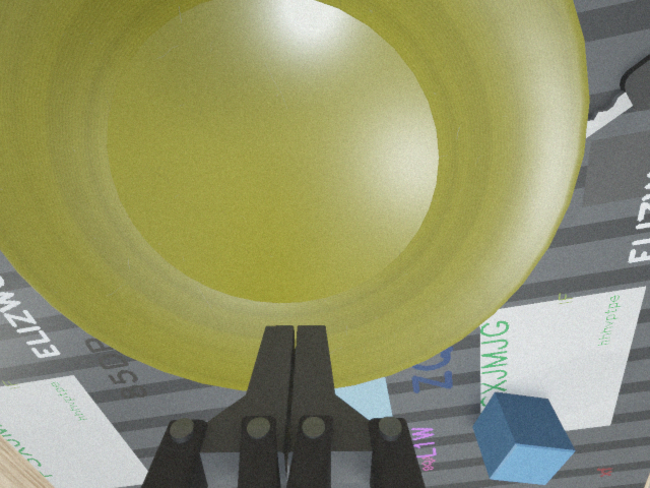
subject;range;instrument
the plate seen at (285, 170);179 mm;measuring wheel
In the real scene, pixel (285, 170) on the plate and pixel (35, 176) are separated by 98 mm, point to point.
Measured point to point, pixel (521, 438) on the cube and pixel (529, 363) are 41 mm apart.
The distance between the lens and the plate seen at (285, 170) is 179 mm.
